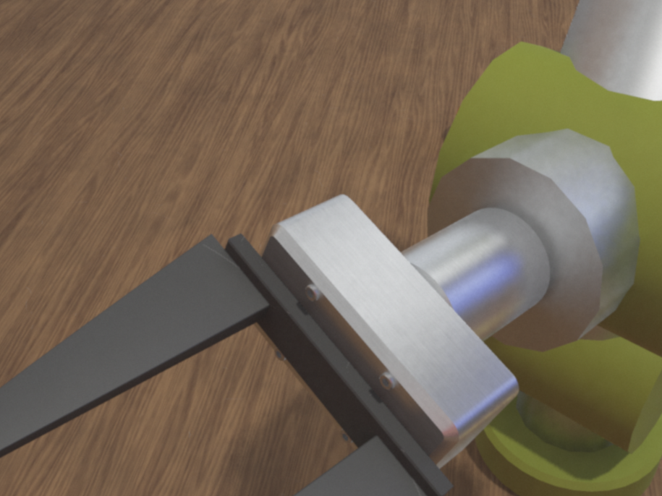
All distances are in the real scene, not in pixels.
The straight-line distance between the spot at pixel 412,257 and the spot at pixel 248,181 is 62.3 centimeters.
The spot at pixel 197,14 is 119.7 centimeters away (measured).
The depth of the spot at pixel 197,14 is 119.7 centimeters.
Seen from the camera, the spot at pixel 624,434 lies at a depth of 50.8 centimeters.
